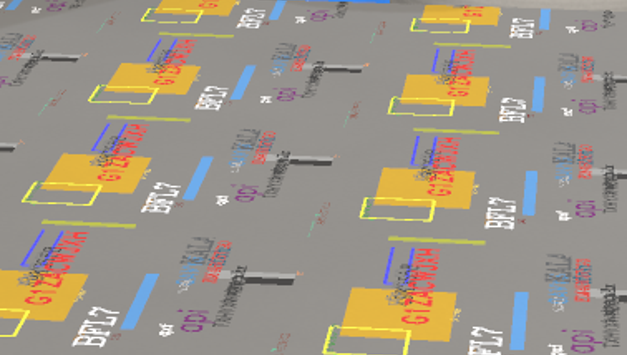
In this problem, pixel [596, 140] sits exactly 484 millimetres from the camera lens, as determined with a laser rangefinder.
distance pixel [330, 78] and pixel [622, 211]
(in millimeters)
97
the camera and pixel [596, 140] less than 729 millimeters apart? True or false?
true
